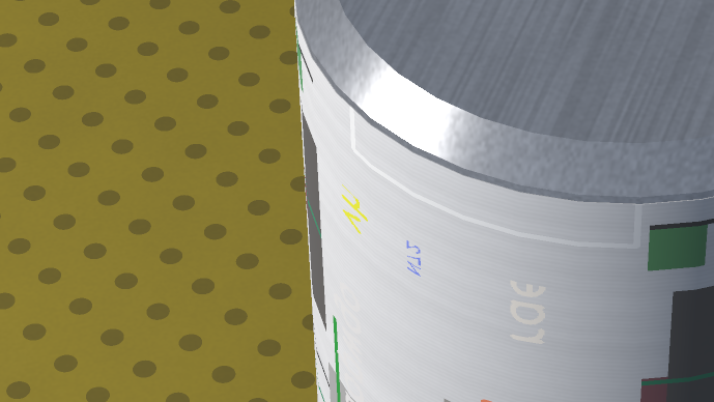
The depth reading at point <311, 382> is 44.2 centimeters.
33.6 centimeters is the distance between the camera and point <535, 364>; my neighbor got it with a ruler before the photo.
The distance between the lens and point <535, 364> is 33.6 centimeters.
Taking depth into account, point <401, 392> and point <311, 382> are 9 centimeters apart.
